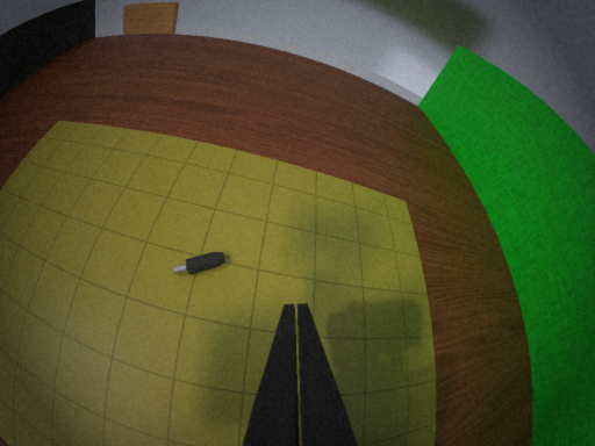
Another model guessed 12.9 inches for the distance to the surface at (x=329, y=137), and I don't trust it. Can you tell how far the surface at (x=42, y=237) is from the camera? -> About 4.4 inches from the camera.
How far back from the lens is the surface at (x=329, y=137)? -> I'd say 12.4 inches.
